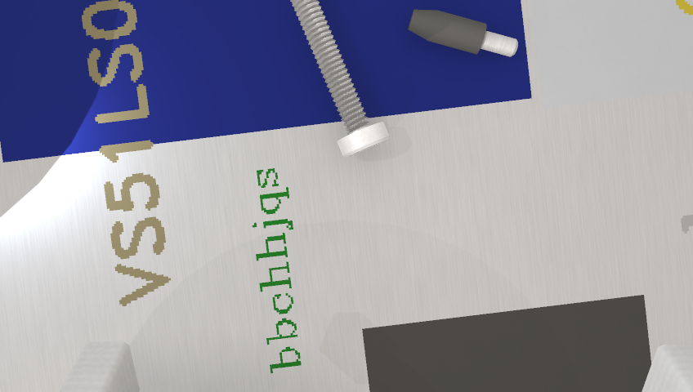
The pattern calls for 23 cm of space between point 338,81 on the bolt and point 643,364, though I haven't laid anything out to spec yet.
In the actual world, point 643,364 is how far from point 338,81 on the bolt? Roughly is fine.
13 cm
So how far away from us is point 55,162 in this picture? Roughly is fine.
18 cm
